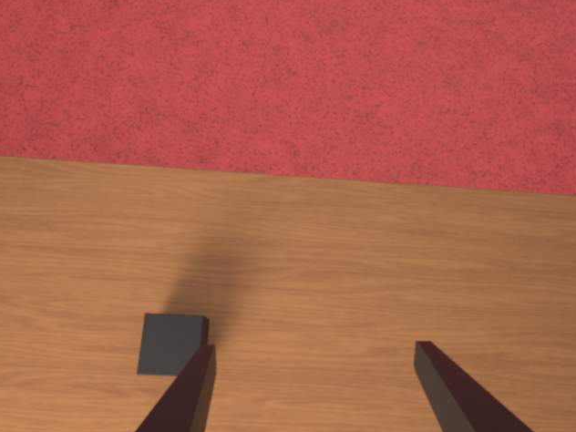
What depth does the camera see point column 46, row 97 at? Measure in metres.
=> 1.174 meters.
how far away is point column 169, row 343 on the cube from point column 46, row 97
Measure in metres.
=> 1.093 meters.
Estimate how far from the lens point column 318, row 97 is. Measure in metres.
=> 1.226 meters.
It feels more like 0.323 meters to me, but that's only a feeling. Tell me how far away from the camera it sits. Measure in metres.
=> 1.226 meters.
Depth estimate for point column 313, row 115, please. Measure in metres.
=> 1.207 meters.
